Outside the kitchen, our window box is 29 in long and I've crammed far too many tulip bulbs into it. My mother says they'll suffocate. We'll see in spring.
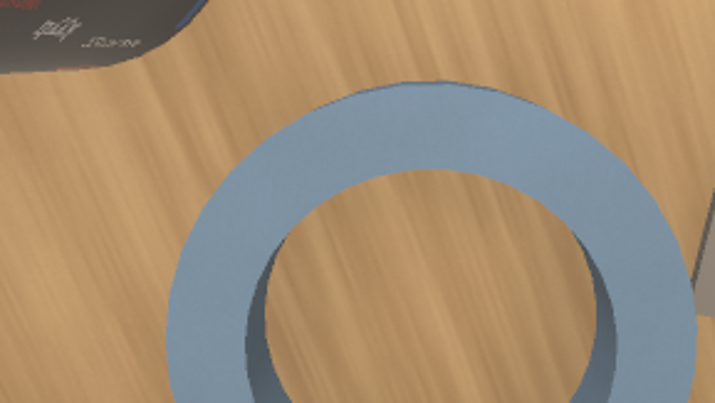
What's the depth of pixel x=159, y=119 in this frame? 8 in
